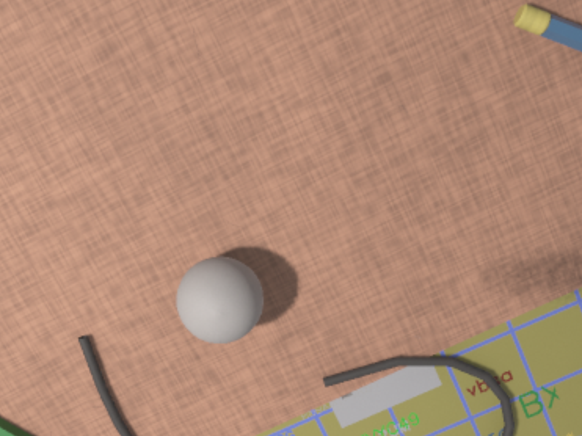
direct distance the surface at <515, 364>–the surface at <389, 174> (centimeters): 12.8
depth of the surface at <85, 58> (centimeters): 32.8
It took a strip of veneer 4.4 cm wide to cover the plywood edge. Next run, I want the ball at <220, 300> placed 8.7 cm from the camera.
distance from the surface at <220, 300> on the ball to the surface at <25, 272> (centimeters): 11.1
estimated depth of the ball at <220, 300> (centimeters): 31.1
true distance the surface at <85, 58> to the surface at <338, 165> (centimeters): 13.3
